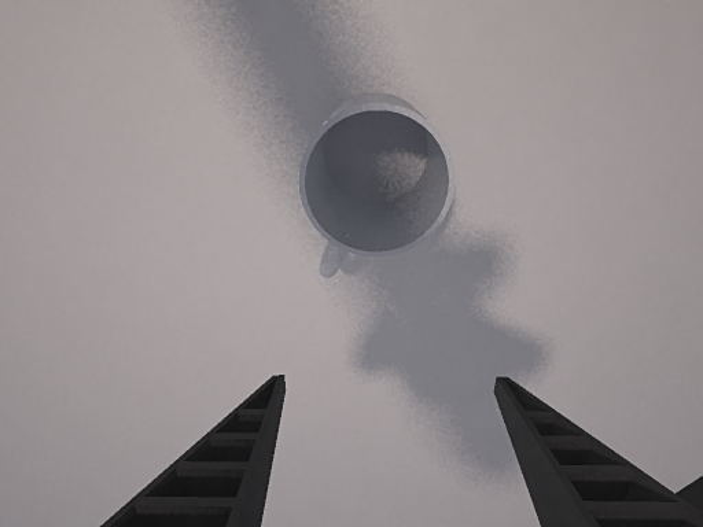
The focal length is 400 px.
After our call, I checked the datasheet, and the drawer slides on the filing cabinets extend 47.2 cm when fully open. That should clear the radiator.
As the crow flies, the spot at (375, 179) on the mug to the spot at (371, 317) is 12 cm.
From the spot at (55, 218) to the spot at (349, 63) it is 25.6 cm.
